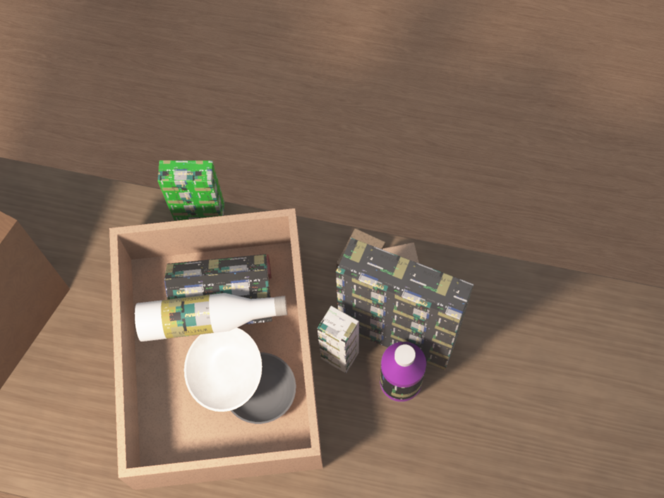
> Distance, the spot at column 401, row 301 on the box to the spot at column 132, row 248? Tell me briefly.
I'd say 1.7 ft.
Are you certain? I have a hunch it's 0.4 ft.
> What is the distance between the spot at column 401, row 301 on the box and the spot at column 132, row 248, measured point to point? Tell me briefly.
Somewhere around 1.7 ft.
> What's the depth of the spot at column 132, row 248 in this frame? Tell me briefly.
5.9 ft from the camera.
